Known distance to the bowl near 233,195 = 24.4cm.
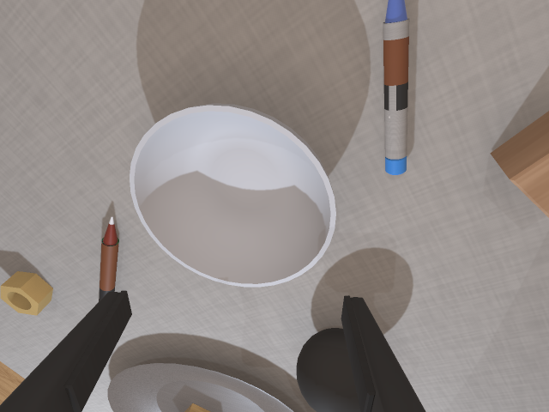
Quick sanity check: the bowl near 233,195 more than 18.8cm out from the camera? Yes
